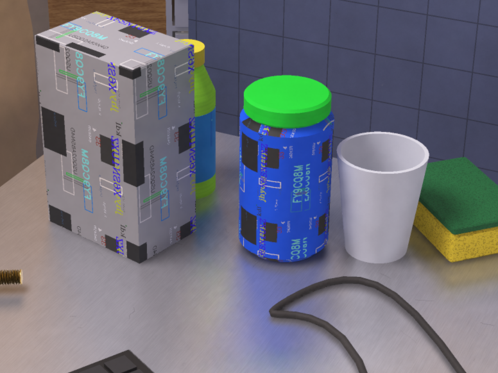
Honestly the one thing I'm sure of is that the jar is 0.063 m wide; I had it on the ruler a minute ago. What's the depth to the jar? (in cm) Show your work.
Real size ≈ 6.3 cm (as stated)
Endpoints: (239, 166), (331, 170)
Apparent size = sqrt((331 - 239)^2 + (170 - 166)^2) = 92 px
Focal length ≈ 1320 px
Depth = focal length * real size / apparent size = 1320 * 6.3 / 92 = 90.4 cm
